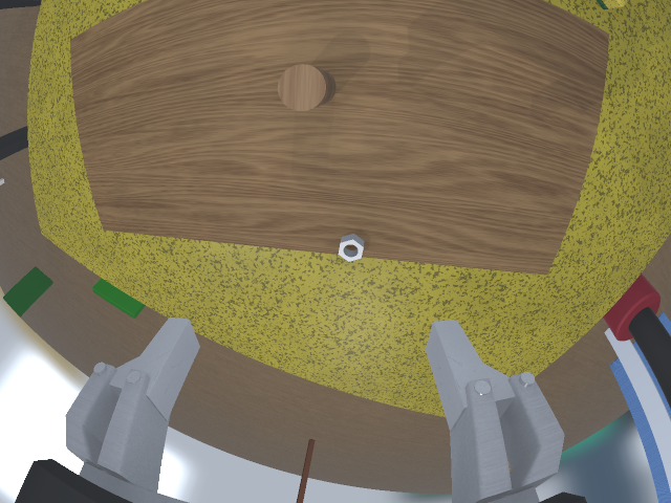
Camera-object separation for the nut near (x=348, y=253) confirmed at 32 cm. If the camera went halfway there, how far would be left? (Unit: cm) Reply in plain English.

It works out to 16 cm.

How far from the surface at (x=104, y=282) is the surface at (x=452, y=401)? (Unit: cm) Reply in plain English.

Straight line: 230.3 cm.

